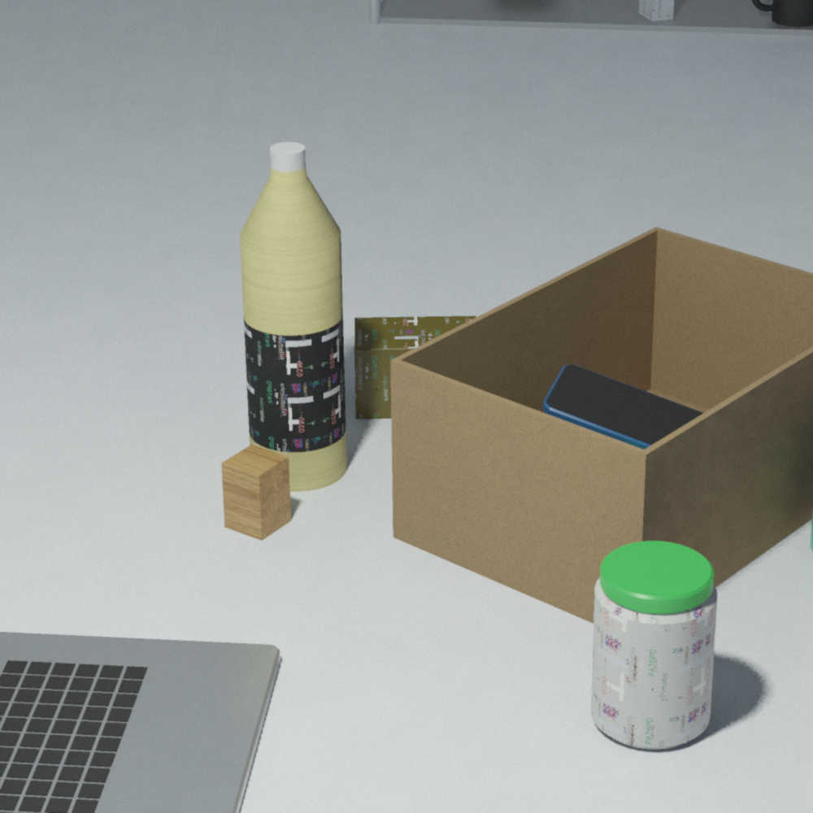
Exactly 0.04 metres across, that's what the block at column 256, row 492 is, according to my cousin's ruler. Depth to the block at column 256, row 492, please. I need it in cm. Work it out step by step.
Real size ≈ 4.0 cm (given)
Edges: (223, 493), (289, 491)
Apparent size = sqrt((289 - 223)^2 + (493 - 491)^2) = 66 px
Focal length ≈ 2250 px
Depth = focal length * real size / apparent size = 2250 * 4.0 / 66 = 136.4 cm
